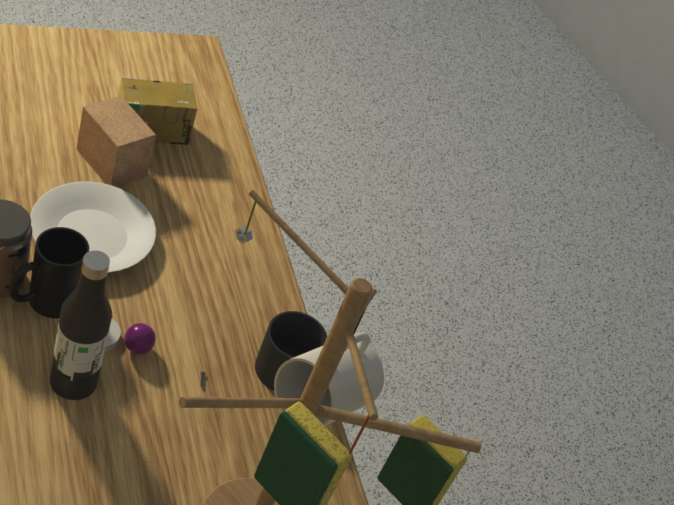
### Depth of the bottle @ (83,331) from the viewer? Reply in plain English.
131.2 centimeters, roughly.

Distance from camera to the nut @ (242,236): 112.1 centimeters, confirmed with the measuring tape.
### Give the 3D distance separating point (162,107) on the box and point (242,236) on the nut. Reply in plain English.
Straight line: 61.8 centimeters.

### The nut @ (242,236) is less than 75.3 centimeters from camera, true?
no

